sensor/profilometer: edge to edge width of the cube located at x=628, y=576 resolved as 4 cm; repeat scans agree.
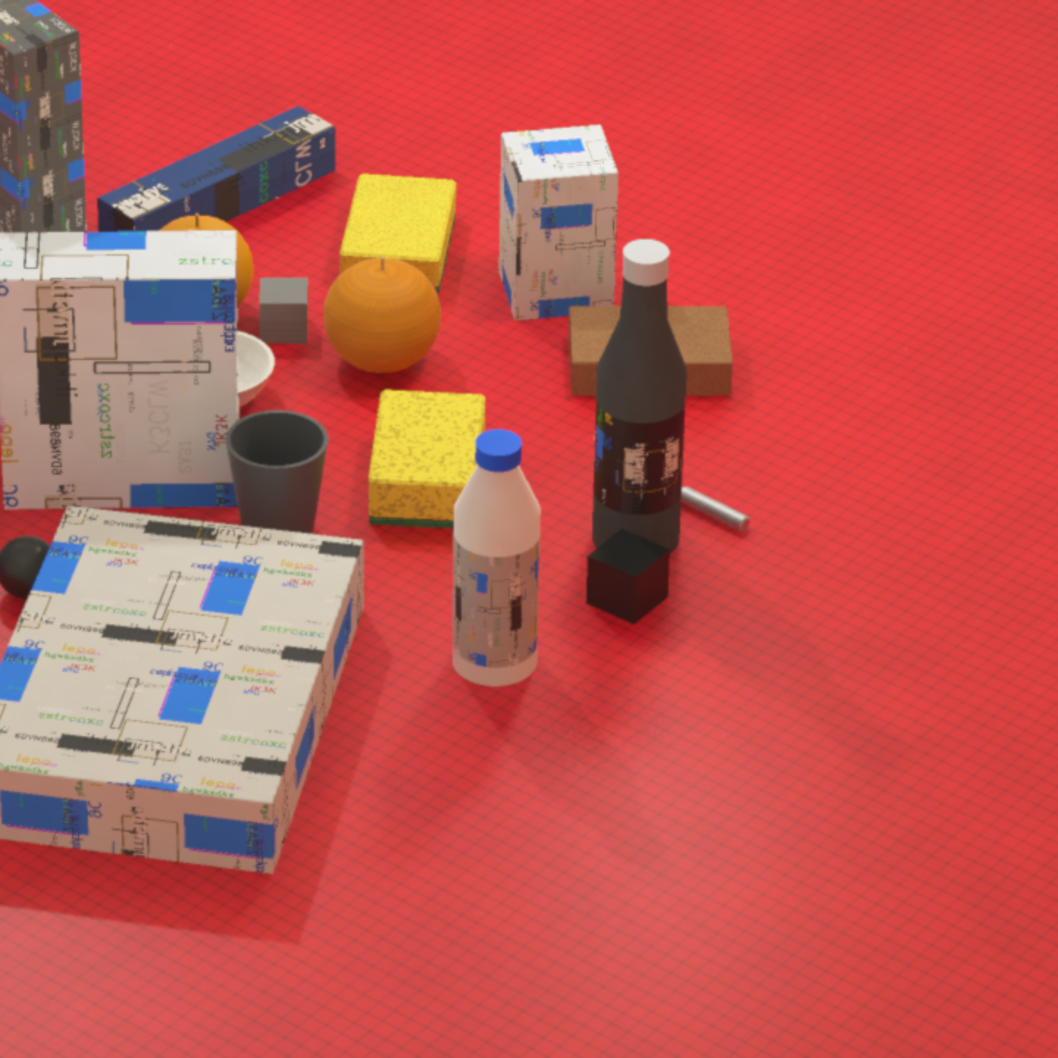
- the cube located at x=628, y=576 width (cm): 4
